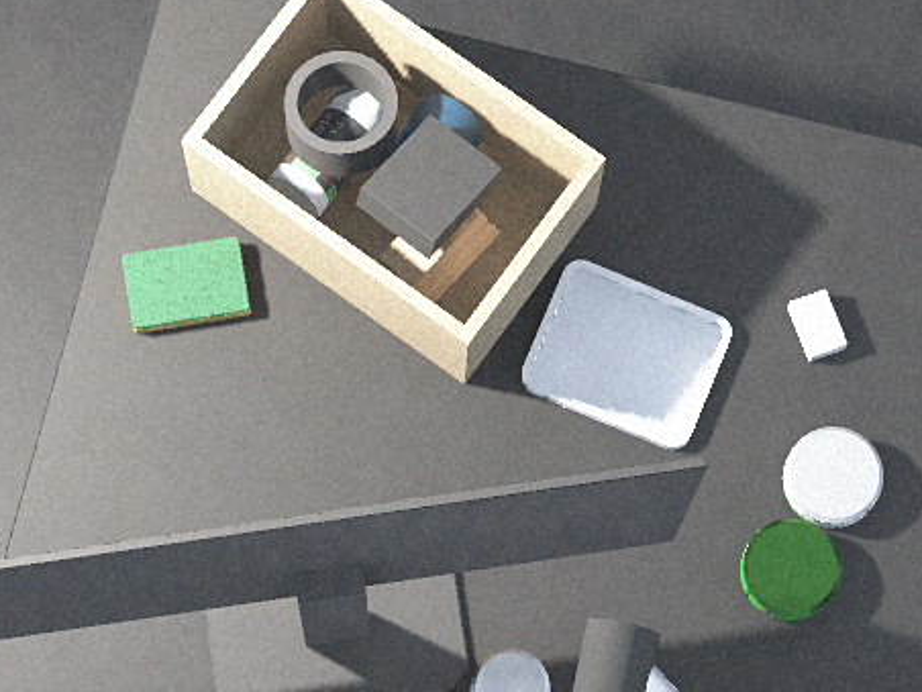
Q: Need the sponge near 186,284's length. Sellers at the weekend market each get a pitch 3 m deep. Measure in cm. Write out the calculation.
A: Distance from the camera ~ 332.8 cm
Edge pixels: (129, 294), (244, 275)
Size in pixels = sqrt((244 - 129)**2 + (294 - 275)**2) = 117 px
Focal length ~ 3780 px
Actual size = distance from the camera * size in pixels / focal length = 332.8 * 117 / 3780 = 10.3 cm
